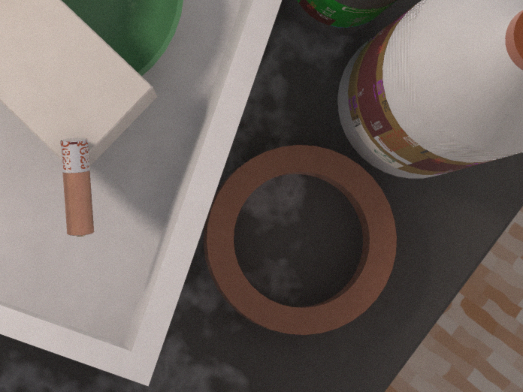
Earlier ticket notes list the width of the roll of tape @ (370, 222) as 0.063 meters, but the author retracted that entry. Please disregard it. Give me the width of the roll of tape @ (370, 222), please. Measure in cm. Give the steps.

Distance: about 112.3 cm
Edges: (214, 283), (385, 197)
Span in the image = sqrt((385 - 214)^2 + (283 - 197)^2) = 191 px
Focal length: about 2010 px
Actual span = distance * span in the image / focal length = 112.3 * 191 / 2010 = 10.7 cm
